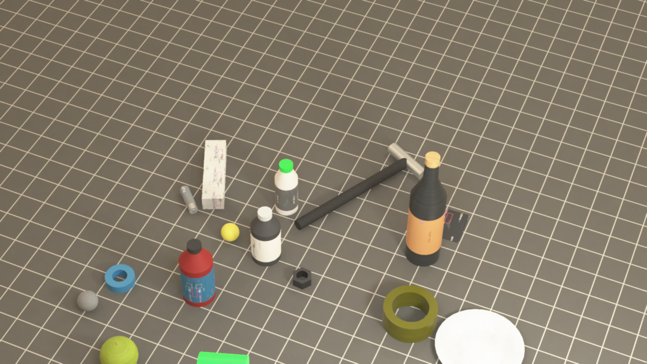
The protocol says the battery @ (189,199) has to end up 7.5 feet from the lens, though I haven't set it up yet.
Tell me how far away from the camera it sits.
9 feet
